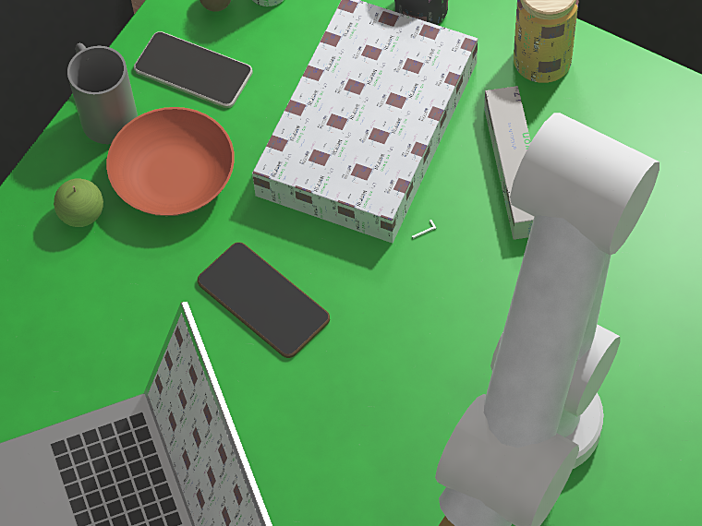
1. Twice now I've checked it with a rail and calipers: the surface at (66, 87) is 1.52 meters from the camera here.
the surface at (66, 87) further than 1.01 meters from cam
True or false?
true
